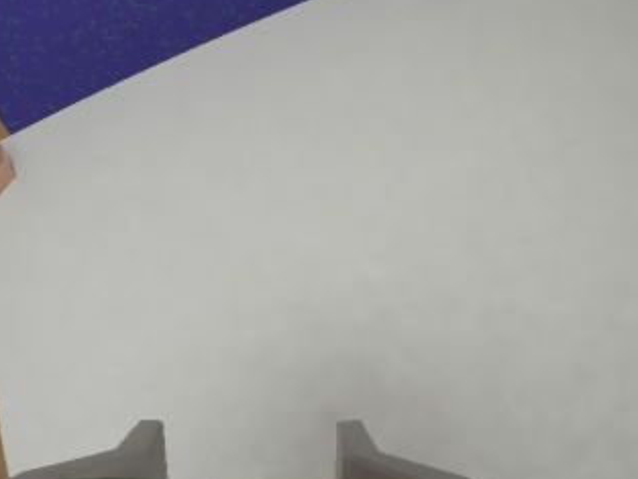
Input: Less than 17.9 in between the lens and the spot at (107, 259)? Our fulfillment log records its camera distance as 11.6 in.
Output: Yes
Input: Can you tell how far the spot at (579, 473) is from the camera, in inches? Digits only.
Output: 8.2
